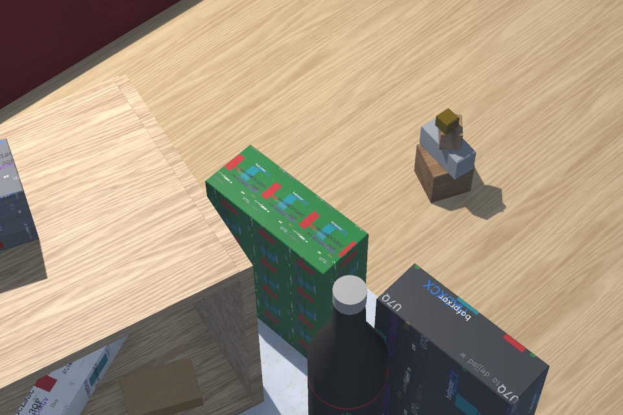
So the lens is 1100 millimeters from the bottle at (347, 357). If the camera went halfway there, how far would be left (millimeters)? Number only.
550

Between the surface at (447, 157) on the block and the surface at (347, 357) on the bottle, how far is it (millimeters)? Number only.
383

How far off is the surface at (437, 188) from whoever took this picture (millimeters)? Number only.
1444

